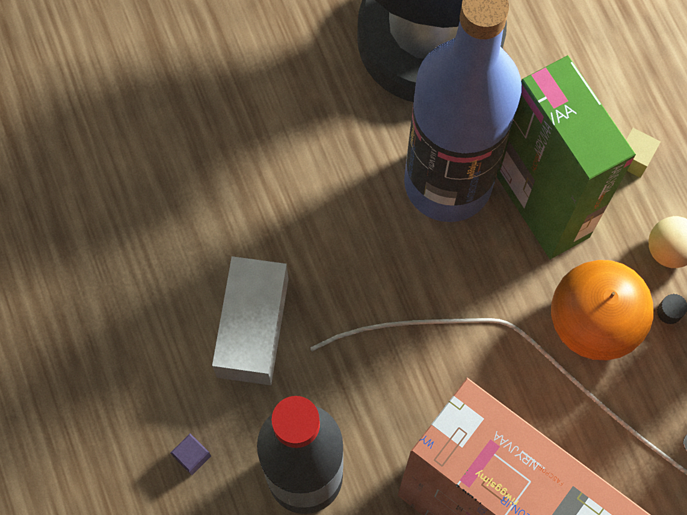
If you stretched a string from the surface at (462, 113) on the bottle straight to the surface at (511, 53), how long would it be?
0.261 m
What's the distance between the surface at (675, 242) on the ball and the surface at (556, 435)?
0.184 m
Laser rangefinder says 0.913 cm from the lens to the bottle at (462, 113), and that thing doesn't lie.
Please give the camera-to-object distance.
It looks closer to 0.913 m, so I'd double-check that 0.913 cm.
